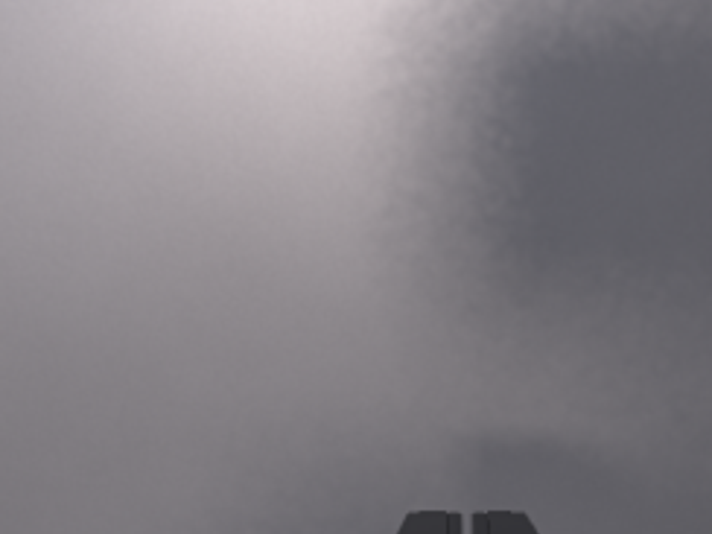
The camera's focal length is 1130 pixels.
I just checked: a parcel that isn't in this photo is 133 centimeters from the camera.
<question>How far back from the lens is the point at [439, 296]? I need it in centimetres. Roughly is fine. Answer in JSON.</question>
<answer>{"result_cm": 15}</answer>
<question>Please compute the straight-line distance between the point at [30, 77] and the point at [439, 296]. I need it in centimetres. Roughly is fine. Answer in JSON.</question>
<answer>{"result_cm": 6}</answer>
